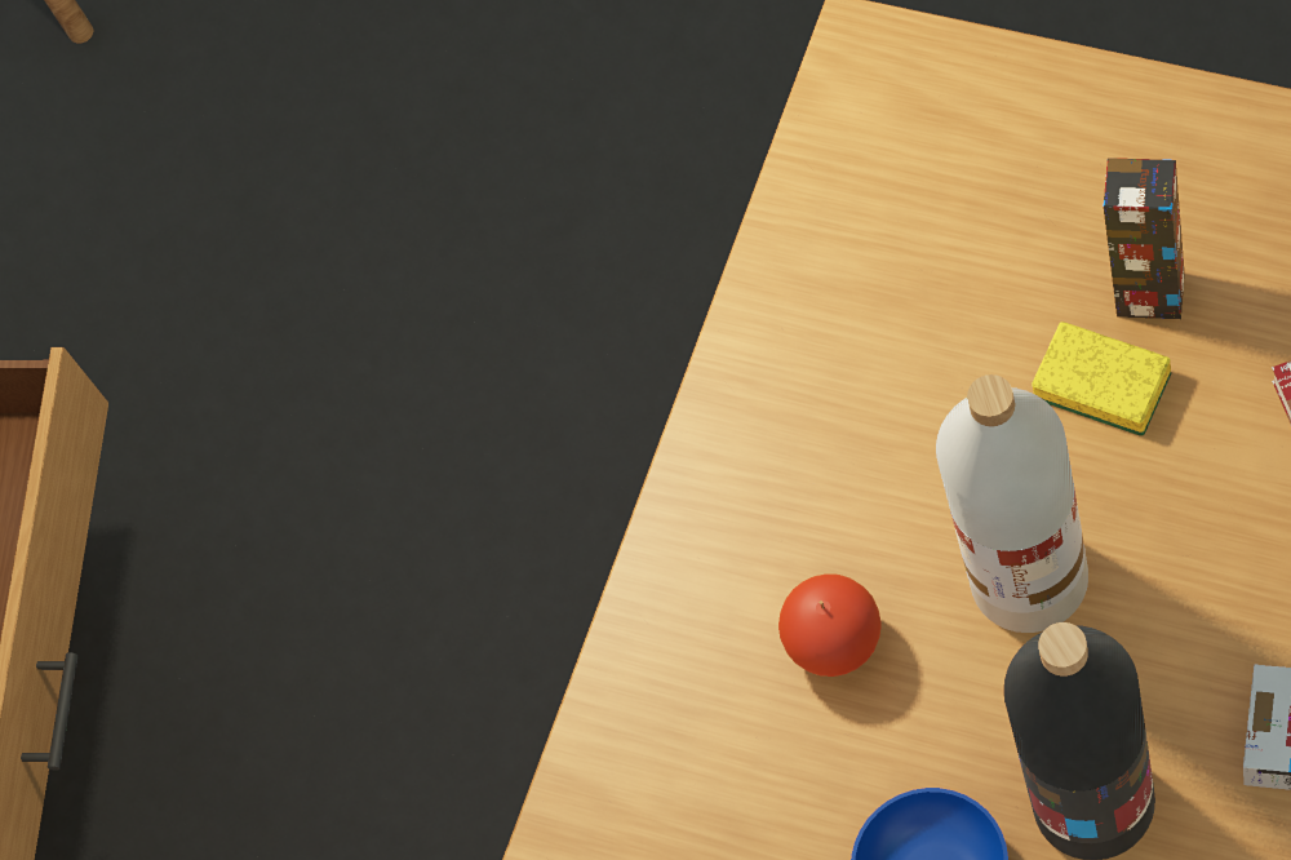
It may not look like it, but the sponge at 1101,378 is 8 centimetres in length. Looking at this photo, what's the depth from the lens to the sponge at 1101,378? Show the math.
Actual size ≈ 8.0 cm (given)
Edges: (1043, 358), (1159, 398)
Size in pixels = √((1159 - 1043)² + (398 - 358)²) = 123 px
Focal length ≈ 3130 px
Depth = focal length × actual size / size in pixels = 3130 × 8.0 / 123 = 203.6 cm
